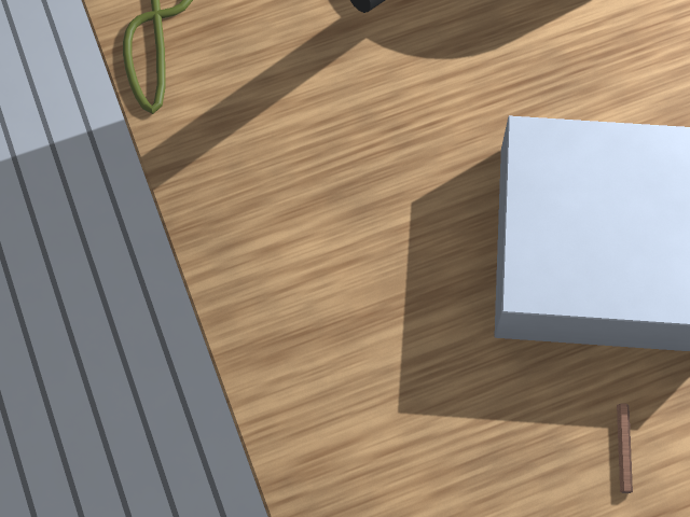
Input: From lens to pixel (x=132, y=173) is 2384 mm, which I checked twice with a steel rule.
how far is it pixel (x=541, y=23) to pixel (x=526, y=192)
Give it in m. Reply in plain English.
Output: It comes to 0.232 m.
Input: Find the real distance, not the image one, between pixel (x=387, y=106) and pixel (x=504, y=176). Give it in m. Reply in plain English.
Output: It comes to 0.149 m.
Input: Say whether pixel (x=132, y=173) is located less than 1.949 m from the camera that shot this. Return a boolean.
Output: False
